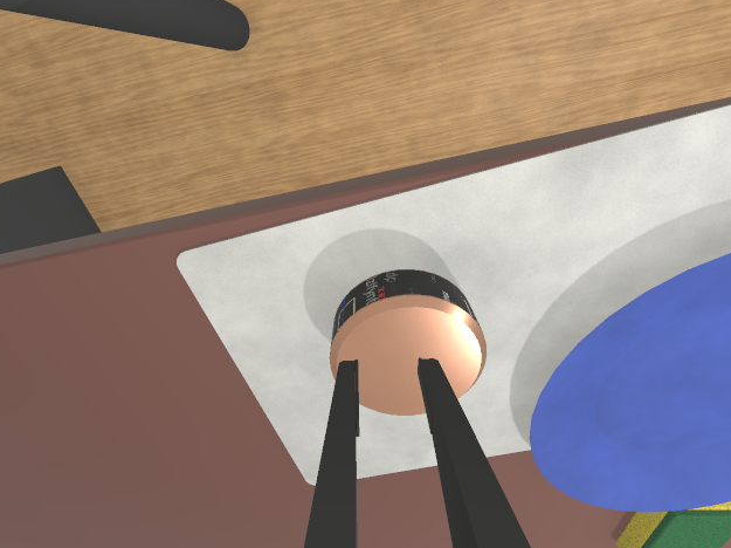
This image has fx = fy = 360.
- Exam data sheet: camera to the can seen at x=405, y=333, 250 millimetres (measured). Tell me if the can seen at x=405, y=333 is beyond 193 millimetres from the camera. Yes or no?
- yes
